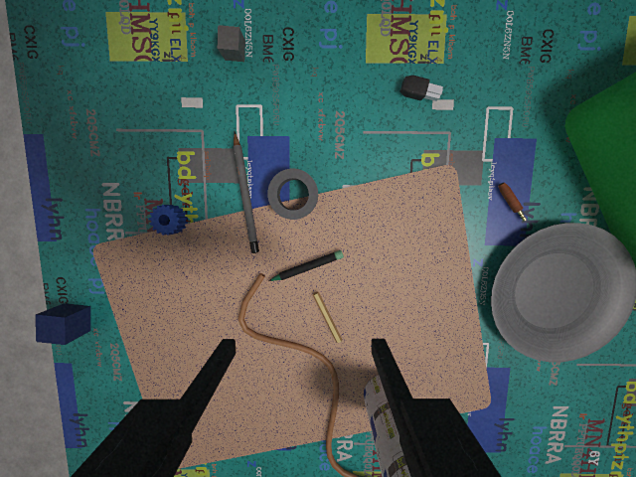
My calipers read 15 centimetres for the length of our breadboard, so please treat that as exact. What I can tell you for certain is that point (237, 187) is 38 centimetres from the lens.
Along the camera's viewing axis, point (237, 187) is 38 centimetres out.
